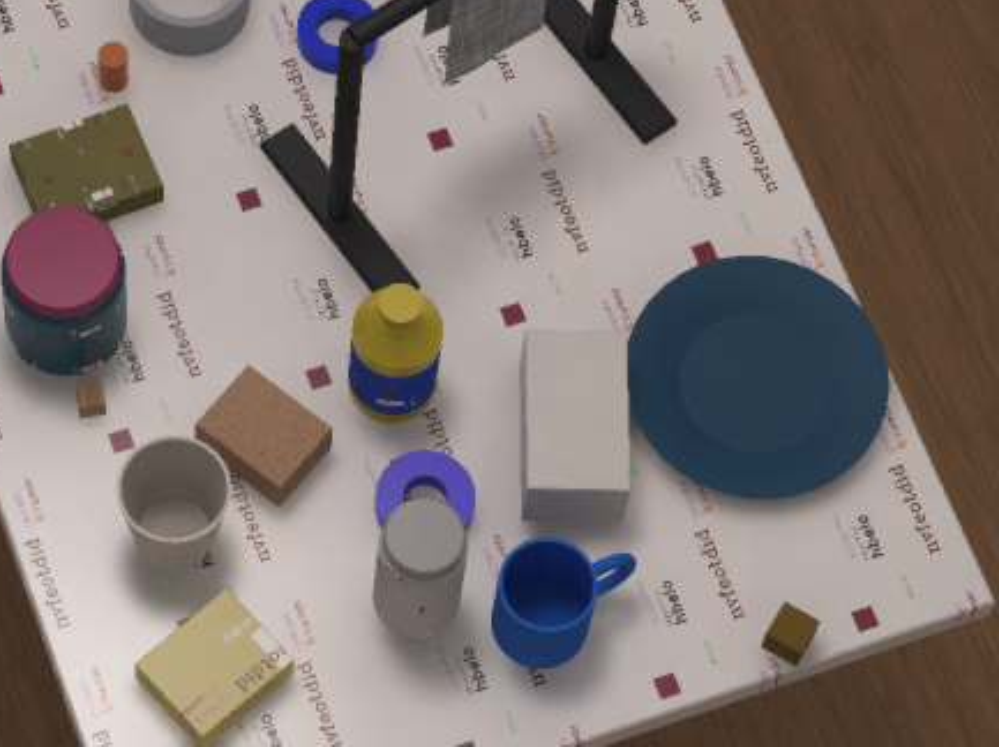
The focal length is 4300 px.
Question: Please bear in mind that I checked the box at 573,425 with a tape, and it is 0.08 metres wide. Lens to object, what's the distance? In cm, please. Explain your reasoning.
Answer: True size = 8.0 cm (given)
Edges: (520, 426), (628, 426)
Size in pixels = 628 - 520 = 108 px
Depth = focal length * true size / size in pixels = 4300 * 8.0 / 108 = 318.5 cm
